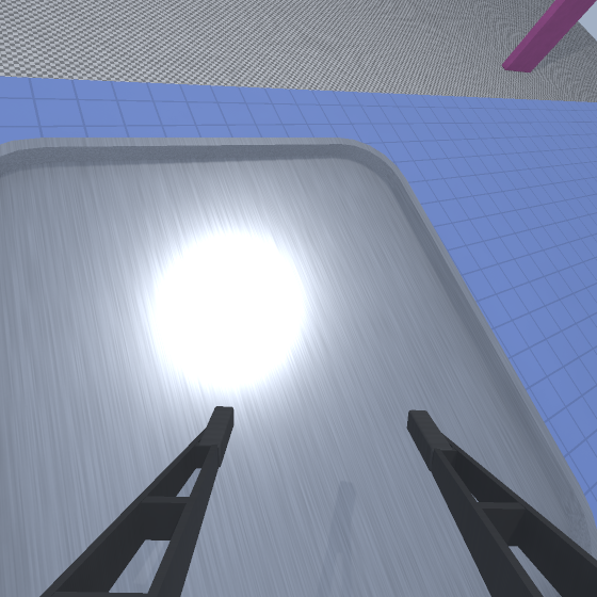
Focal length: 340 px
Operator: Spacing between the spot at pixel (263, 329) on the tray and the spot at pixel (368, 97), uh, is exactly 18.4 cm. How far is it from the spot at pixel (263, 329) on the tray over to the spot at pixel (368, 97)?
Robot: 18.4 cm
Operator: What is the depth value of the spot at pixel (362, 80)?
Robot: 118.3 cm
